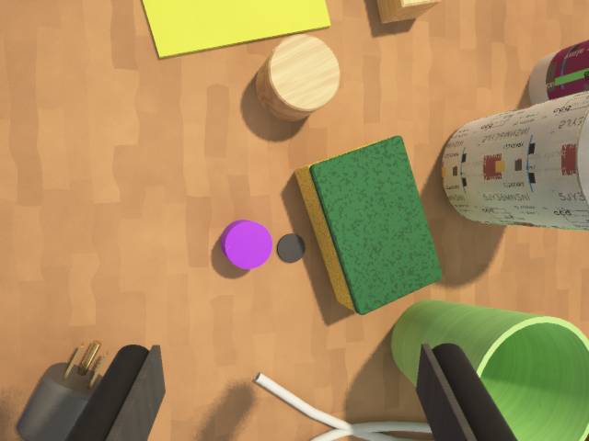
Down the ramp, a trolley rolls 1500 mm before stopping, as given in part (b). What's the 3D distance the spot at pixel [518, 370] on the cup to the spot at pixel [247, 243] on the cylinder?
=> Close to 184 mm.
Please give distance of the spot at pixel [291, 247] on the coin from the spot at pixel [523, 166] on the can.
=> About 137 mm.
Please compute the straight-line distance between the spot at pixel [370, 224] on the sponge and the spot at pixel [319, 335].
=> I'd say 83 mm.
